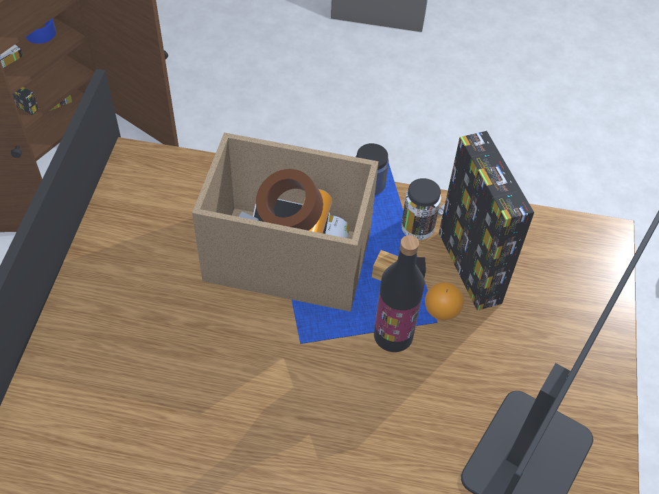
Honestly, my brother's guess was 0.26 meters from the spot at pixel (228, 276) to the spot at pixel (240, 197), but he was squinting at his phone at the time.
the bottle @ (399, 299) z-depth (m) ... 1.55
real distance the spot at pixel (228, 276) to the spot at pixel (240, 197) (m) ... 0.19
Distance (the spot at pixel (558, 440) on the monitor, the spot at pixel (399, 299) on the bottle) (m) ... 0.38
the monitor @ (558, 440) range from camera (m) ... 1.59
